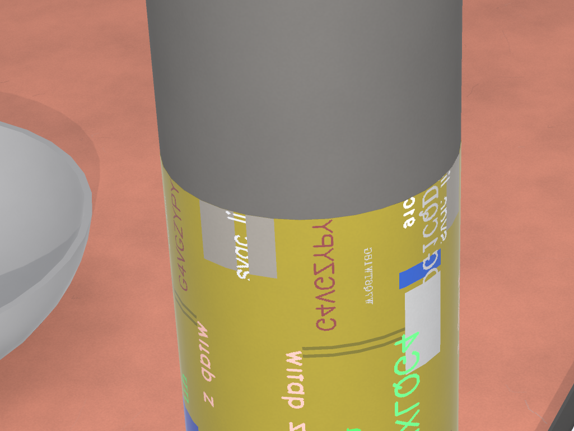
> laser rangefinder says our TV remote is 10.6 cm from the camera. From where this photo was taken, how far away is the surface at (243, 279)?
48.4 cm.
